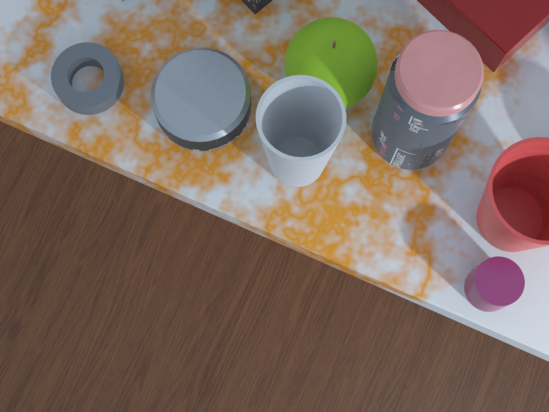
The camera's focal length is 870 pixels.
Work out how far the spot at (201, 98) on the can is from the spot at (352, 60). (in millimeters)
About 131 mm.
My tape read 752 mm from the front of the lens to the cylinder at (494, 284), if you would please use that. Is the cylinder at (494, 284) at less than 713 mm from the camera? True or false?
false
